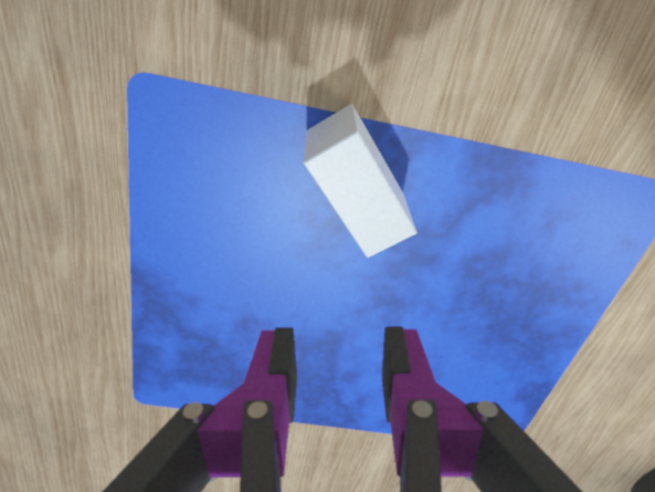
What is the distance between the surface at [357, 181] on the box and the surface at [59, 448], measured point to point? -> 36 centimeters
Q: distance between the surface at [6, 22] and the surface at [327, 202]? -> 18 centimeters
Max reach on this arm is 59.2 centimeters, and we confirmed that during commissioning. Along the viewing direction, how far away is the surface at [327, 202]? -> 26.7 centimeters
